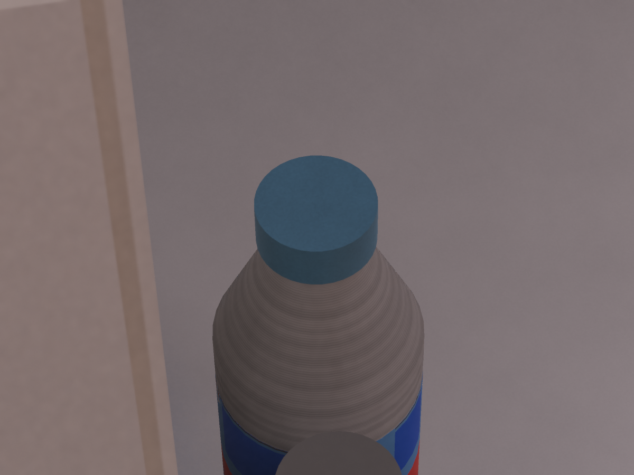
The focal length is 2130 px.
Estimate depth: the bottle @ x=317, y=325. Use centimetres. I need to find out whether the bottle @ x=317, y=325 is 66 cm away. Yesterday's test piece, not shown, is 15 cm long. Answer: 53
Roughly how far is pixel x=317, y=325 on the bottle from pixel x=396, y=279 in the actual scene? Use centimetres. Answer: 3
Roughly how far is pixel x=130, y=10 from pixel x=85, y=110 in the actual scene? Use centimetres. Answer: 52
